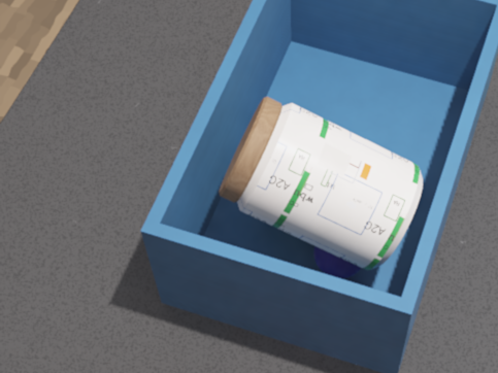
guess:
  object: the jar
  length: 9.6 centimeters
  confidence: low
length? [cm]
13.3 cm
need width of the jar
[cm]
8.5 cm
